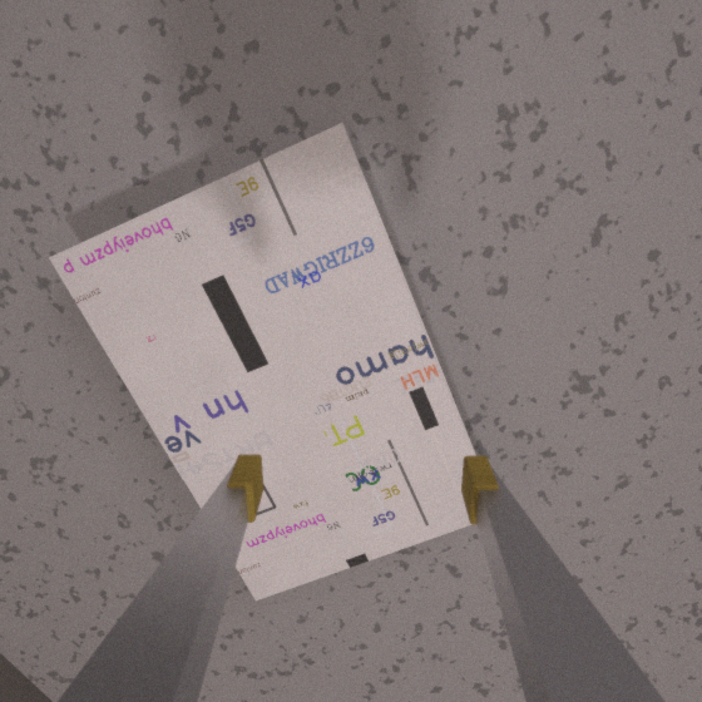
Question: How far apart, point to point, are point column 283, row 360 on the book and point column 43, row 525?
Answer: 17.6 centimetres

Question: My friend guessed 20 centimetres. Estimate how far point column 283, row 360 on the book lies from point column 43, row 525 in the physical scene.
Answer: 17.6 centimetres

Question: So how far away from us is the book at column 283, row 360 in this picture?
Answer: 25 centimetres

